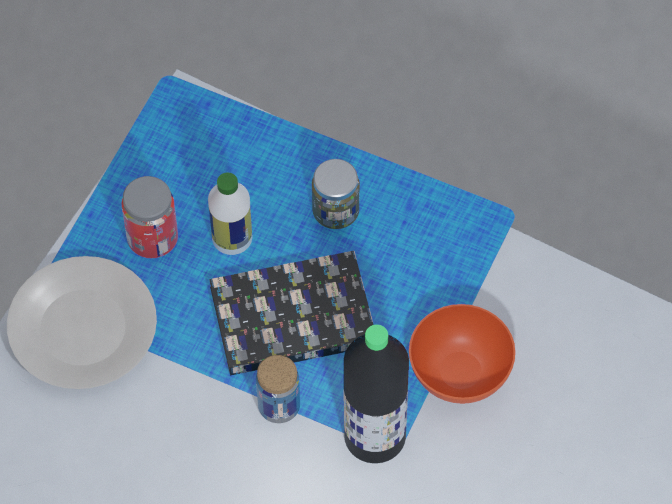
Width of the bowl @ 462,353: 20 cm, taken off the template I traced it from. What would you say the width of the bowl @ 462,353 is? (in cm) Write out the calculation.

Physical size = 20.0 cm (from the question)
Answer: 20.0 cm
